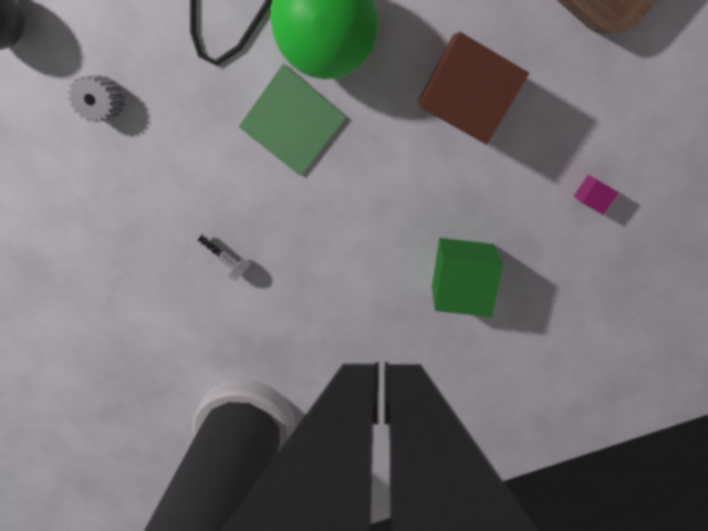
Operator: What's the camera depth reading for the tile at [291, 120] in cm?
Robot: Approximately 37.7 centimetres.
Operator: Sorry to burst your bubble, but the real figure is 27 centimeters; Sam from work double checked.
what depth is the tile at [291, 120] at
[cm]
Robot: It's 27 centimetres, as stated.
